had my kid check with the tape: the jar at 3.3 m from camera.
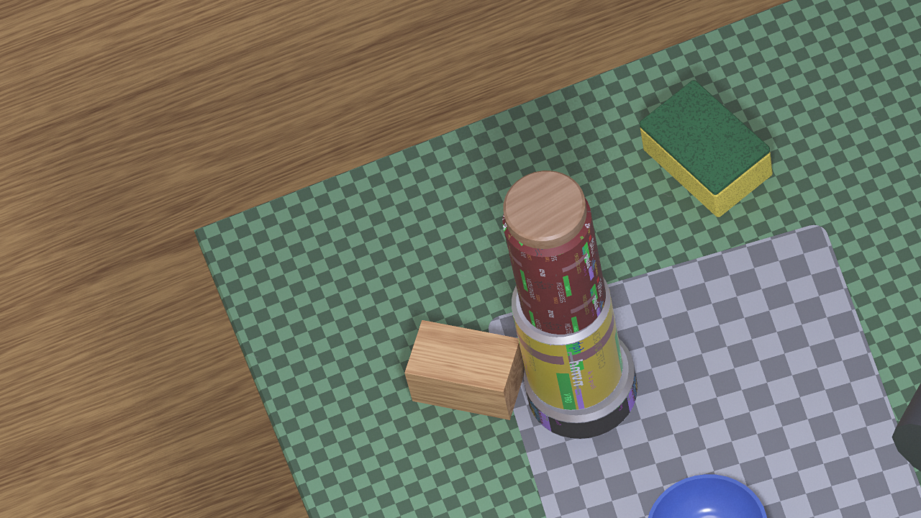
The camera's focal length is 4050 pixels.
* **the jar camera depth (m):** 3.3
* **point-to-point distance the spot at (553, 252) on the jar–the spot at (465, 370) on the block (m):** 0.27
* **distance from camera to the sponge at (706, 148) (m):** 3.64
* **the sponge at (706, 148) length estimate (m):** 0.11
